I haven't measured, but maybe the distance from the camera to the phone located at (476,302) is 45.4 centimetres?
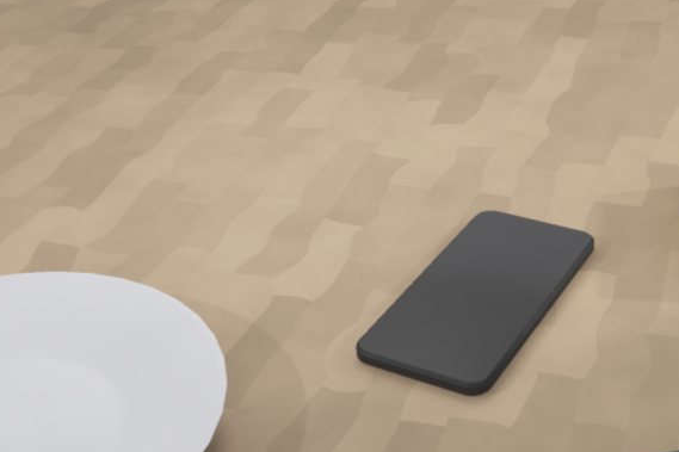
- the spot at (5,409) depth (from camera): 54.6 centimetres
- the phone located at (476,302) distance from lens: 58.3 centimetres
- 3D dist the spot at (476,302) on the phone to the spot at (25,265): 27 centimetres
